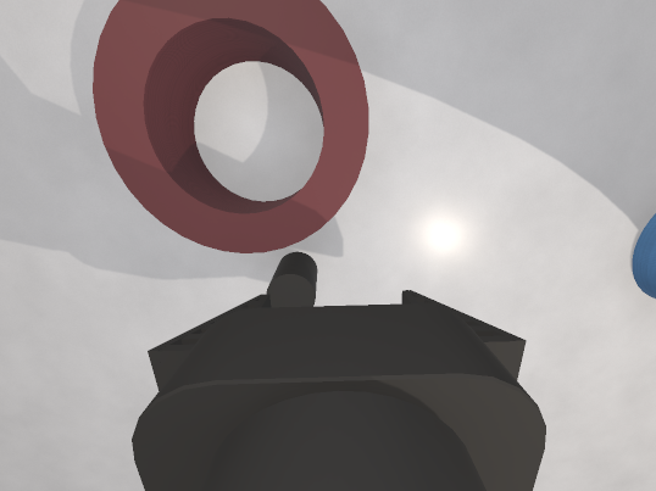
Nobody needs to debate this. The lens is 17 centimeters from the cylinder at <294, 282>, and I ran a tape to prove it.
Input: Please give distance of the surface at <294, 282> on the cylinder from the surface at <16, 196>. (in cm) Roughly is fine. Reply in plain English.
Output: I get 20 centimeters.
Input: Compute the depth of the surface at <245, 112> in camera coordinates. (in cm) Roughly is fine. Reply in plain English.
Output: 19 centimeters from the camera.
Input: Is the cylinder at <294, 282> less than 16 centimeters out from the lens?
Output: nope
